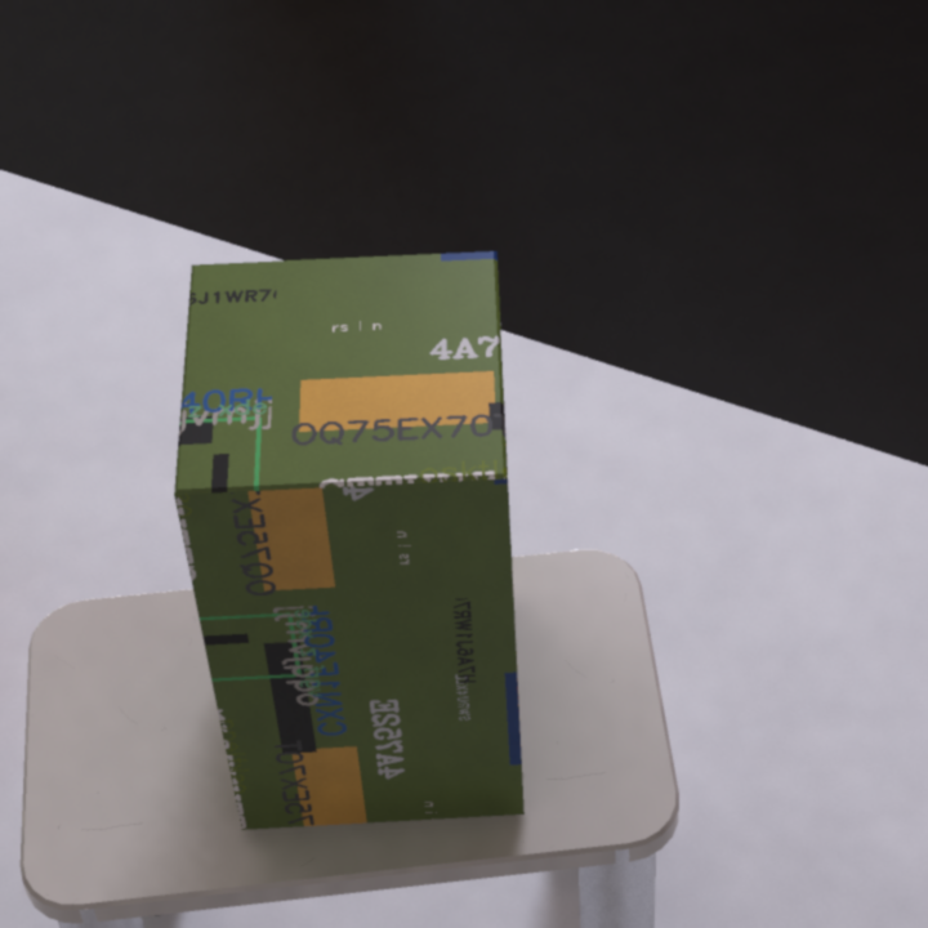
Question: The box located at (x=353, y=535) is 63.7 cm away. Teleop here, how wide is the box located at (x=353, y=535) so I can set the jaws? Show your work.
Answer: Distance from the camera ≈ 63.7 cm (given)
Opposite edges: (184, 548), (509, 533)
Apparent size = √((509 − 184)² + (548 − 533)²) = 325 px
Focal length ≈ 2430 px
Actual size = distance from the camera × apparent size / focal length = 63.7 × 325 / 2430 = 8.5 cm
